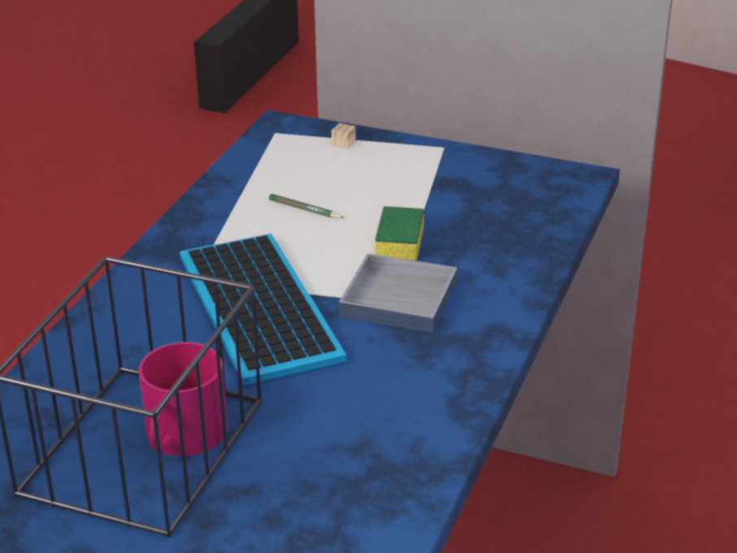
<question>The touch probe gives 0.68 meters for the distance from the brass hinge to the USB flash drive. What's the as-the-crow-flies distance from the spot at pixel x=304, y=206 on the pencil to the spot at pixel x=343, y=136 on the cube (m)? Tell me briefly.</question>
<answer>Close to 0.2 meters.</answer>
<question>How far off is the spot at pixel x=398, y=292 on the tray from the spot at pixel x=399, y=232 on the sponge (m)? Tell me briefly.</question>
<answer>Around 0.11 meters.</answer>
